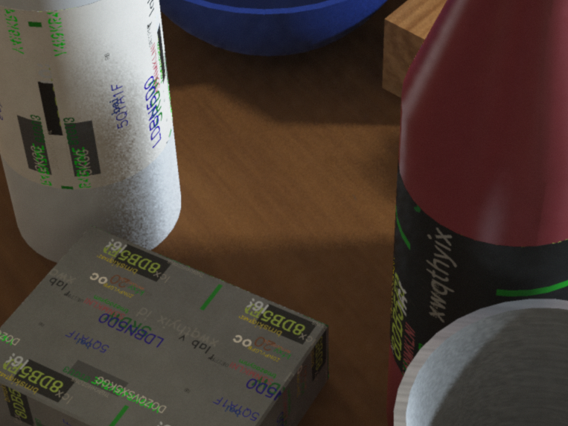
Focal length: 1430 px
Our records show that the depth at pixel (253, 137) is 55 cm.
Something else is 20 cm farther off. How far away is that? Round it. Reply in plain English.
Going by the figure you gave, it's 75 cm.
